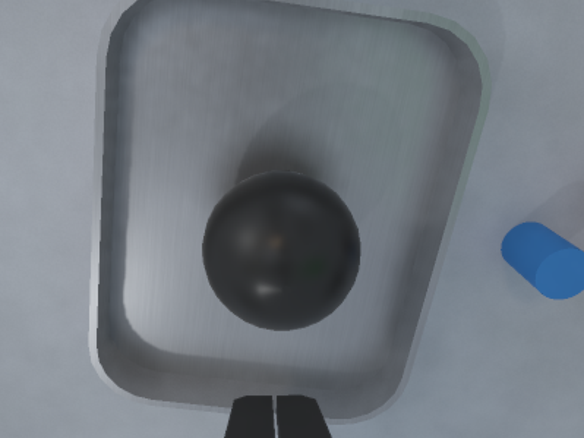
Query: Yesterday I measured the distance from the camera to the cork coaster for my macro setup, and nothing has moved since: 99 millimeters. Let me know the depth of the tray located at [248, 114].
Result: 179 millimeters.
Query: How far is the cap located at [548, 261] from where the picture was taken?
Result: 188 millimeters.
